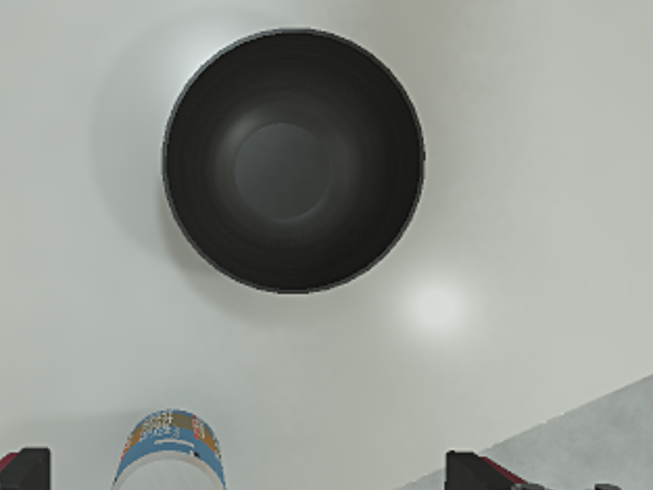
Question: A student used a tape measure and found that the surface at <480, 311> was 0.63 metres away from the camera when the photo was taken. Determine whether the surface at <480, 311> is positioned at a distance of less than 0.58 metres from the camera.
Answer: no

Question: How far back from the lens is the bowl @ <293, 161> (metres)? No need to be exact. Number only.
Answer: 0.59

